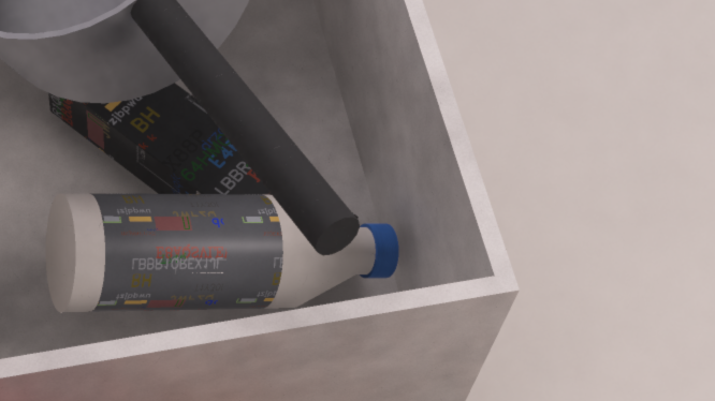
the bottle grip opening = 2.3 inches
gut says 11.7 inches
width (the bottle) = 2.3 inches
